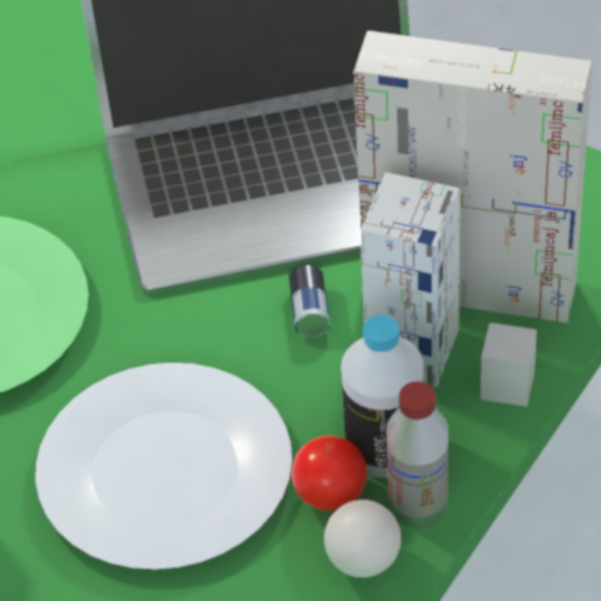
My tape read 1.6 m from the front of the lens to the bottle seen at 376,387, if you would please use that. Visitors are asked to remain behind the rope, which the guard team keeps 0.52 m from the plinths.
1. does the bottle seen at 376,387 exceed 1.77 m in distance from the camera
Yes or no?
no
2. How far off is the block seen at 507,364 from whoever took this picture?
1.69 m
